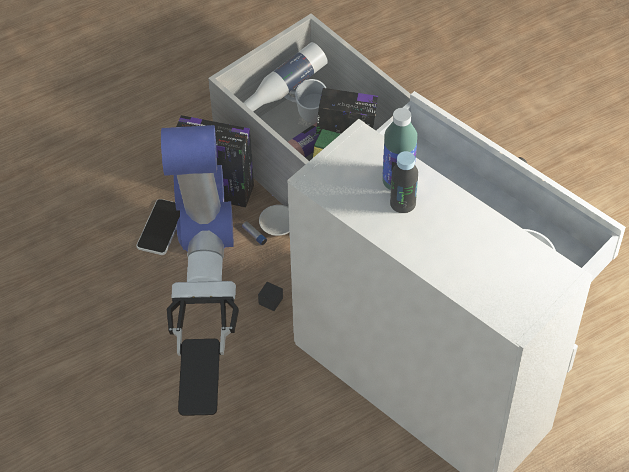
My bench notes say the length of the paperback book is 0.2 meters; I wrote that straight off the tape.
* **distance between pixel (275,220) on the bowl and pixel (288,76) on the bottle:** 0.32 meters
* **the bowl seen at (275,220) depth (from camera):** 3.09 meters
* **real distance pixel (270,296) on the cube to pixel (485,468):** 0.6 meters
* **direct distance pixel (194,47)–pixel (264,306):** 0.79 meters
